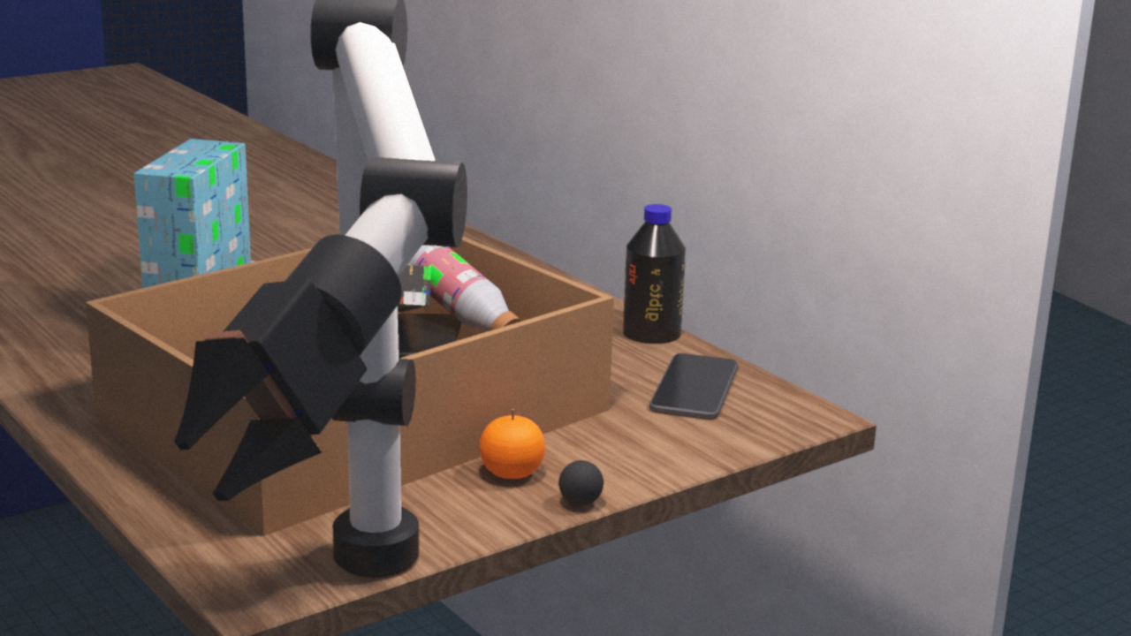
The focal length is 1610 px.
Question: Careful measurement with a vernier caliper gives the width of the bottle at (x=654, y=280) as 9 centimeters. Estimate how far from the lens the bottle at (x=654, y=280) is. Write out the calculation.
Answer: Real size ~ 9.0 cm, as given
Endpoints: (626, 272), (684, 275)
Apparent size = sqrt((684 - 626)**2 + (275 - 272)**2) = 58 px
Depth = focal length * real size / apparent size = 1610 * 9.0 / 58 = 249.8 cm
